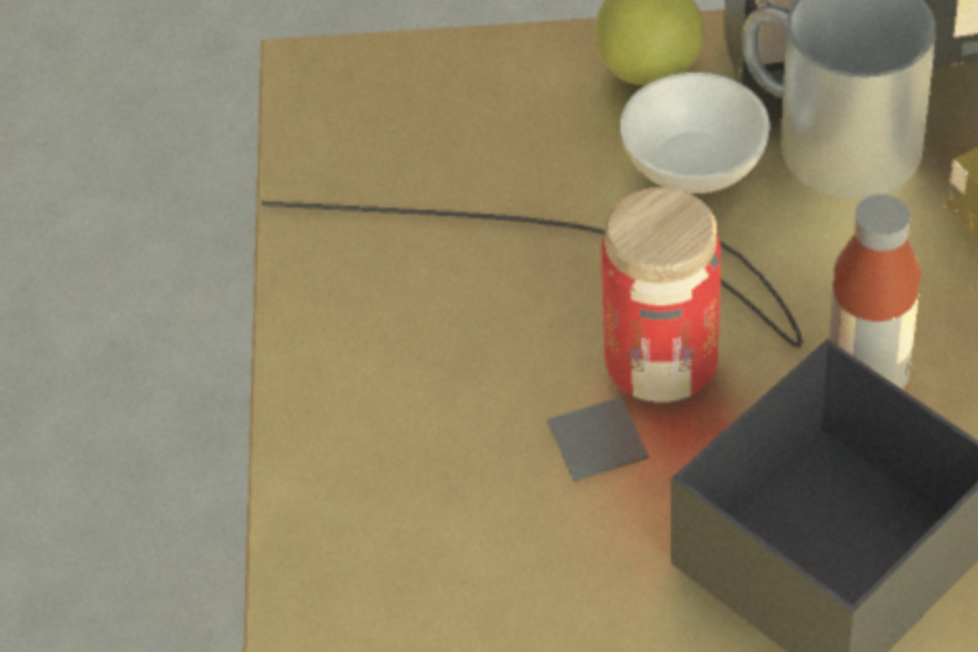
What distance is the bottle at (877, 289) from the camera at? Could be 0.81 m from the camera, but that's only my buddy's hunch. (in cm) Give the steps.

True size ≈ 4.6 cm
Endpoints: (834, 286), (917, 295)
Size in pixels = √((917 - 834)² + (295 - 286)²) = 83 px
Focal length ≈ 2380 px
Distance from the camera = focal length · true size / size in pixels = 2380 · 4.6 / 83 = 131.9 cm
